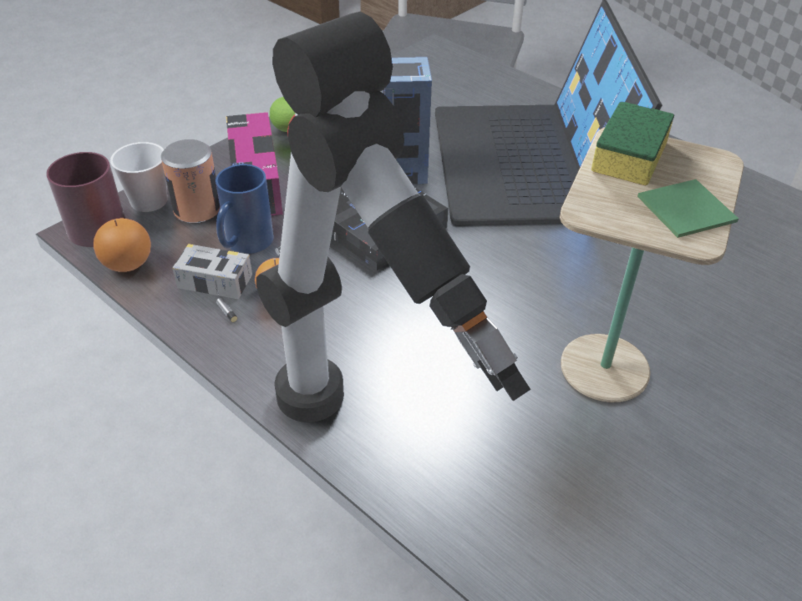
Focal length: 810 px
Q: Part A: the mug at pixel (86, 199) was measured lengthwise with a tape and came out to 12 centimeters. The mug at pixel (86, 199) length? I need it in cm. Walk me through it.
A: Actual size ≈ 12.0 cm (your figure)
So the length is 12.0 cm.
